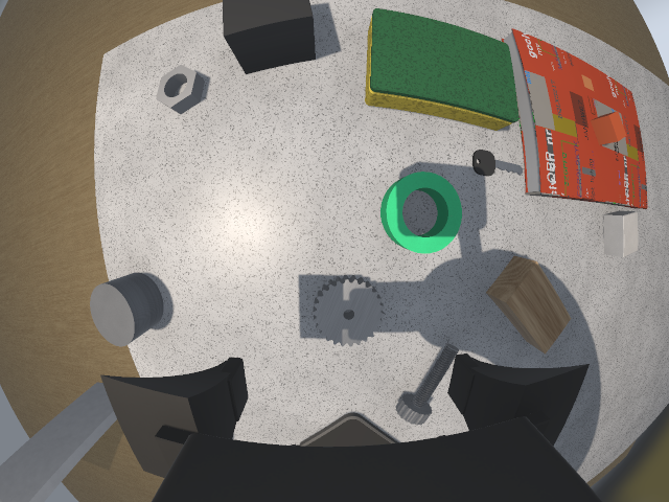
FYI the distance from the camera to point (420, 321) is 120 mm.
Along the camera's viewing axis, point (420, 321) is 120 mm out.
